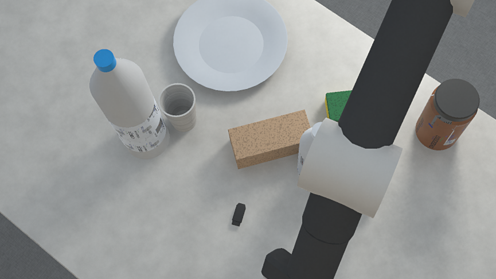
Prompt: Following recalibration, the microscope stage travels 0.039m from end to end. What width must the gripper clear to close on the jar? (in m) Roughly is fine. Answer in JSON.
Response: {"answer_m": 0.08}

